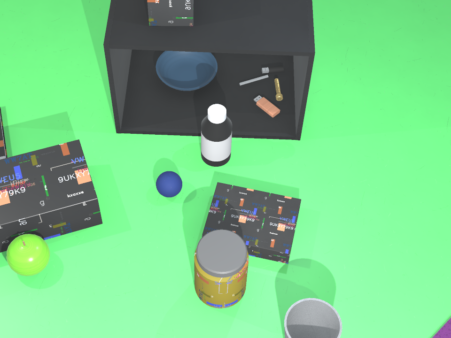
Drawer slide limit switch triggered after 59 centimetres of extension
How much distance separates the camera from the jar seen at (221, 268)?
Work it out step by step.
Physical size ≈ 7.4 cm
Edges: (194, 268), (247, 268)
Size in pixels = 247 - 194 = 53 px
Focal length ≈ 760 px
Depth = focal length · physical size / size in pixels = 760 · 7.4 / 53 = 106.1 cm
